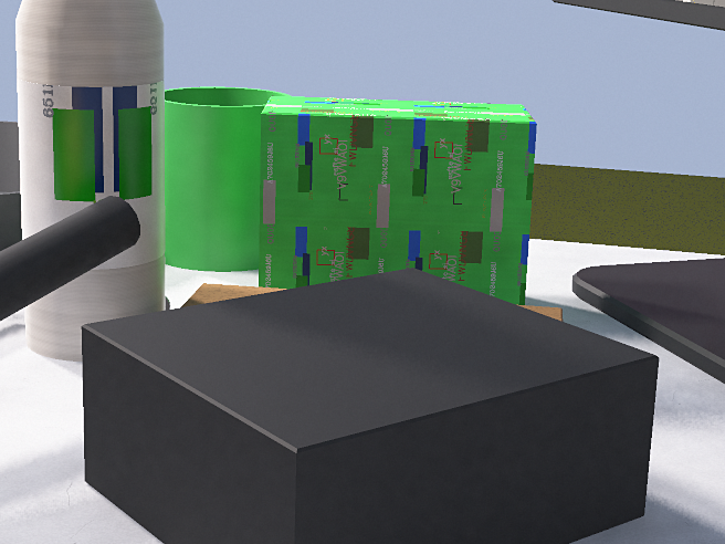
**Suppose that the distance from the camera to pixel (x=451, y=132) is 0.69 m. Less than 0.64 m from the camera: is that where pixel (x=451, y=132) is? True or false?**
false

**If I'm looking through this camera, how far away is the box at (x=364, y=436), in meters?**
0.4 m

